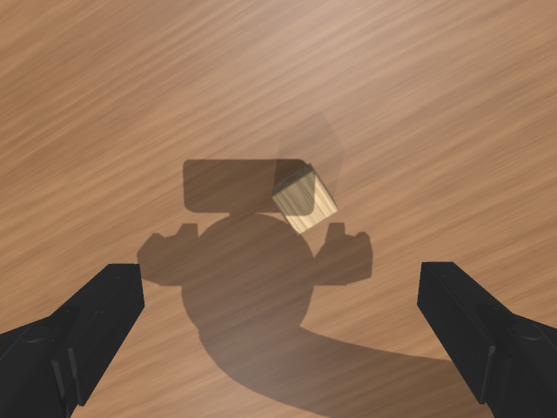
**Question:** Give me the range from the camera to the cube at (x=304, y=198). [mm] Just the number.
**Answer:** 210

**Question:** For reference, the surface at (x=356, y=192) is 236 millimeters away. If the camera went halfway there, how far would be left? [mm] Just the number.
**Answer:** 118

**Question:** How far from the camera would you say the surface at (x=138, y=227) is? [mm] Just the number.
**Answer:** 245

